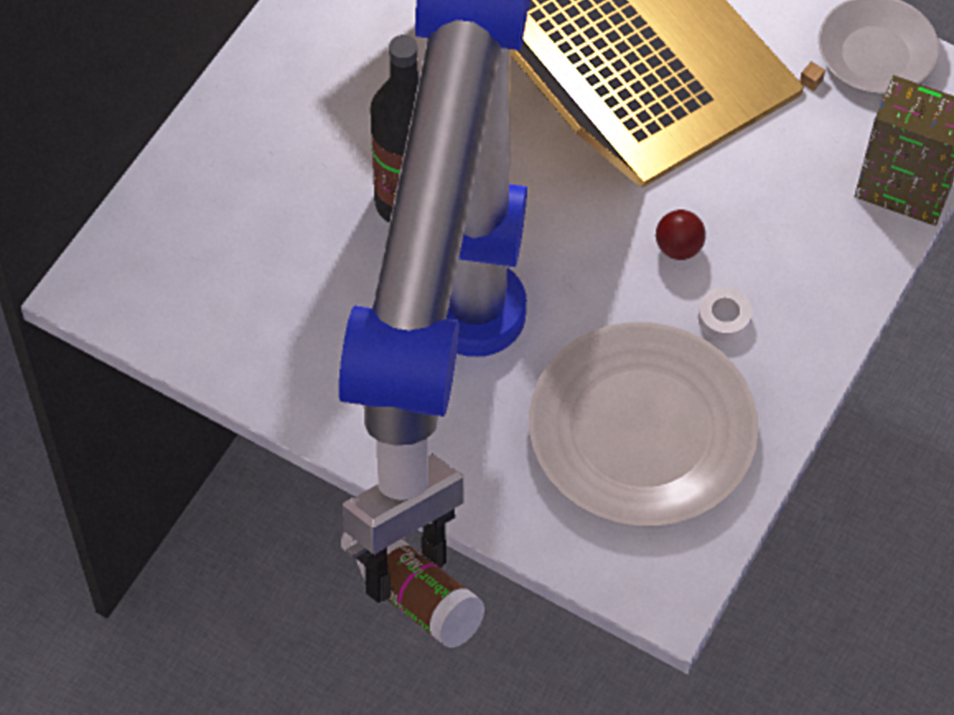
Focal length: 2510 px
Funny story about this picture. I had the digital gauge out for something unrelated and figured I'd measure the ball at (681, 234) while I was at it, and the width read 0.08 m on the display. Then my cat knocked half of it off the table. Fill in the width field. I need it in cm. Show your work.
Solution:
Physical span ≈ 8.0 cm (your figure)
No estimate is needed, so the answer is 8.0 cm.
